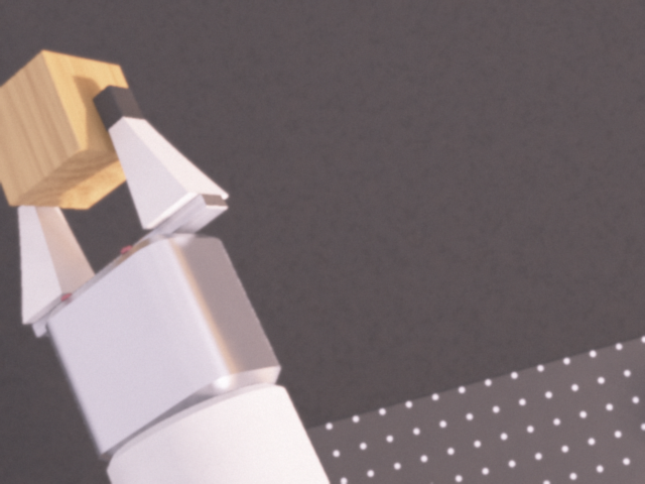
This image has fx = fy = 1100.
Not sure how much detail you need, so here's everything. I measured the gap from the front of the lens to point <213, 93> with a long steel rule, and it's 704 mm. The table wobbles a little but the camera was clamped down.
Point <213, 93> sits 704 mm from the camera.
